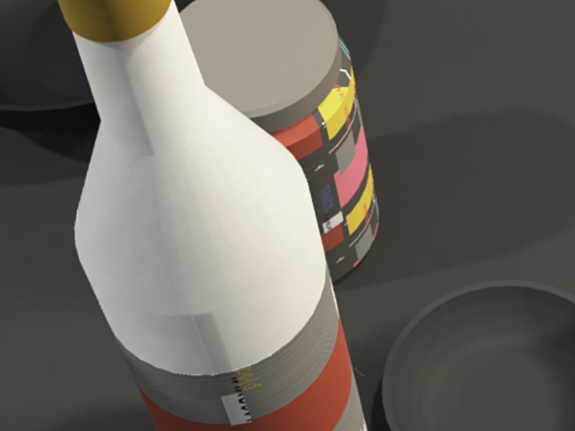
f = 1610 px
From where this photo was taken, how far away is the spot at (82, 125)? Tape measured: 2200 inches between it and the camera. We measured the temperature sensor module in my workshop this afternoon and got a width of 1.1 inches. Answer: I think there's been a mix-up: it looks like 28.8 inches, not 2200 inches.
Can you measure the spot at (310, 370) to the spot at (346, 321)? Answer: 6.3 inches.
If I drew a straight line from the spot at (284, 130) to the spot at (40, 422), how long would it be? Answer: 6.9 inches.
